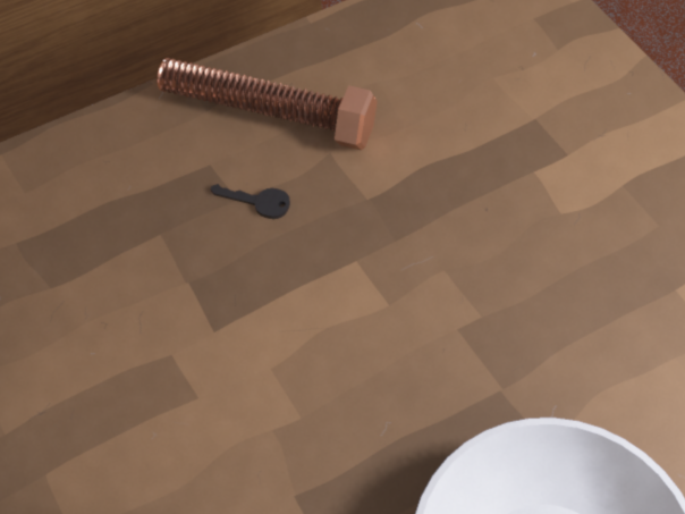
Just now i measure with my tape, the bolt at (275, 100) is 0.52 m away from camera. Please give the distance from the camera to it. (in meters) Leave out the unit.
0.52
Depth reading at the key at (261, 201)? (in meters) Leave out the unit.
0.508
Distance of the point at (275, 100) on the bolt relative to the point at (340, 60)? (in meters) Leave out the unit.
0.058
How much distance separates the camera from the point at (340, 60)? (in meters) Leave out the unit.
0.56
